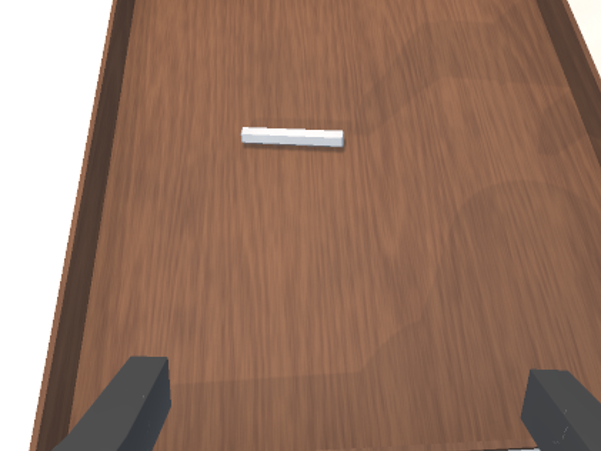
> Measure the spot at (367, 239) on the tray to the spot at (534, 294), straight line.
7.6 centimetres
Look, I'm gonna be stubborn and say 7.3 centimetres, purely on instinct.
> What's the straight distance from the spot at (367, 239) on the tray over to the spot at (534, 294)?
7.6 centimetres
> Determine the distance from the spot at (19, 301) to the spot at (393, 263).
18.2 centimetres
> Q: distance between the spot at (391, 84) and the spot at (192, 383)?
18.7 centimetres
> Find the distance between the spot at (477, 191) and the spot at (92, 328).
19.3 centimetres
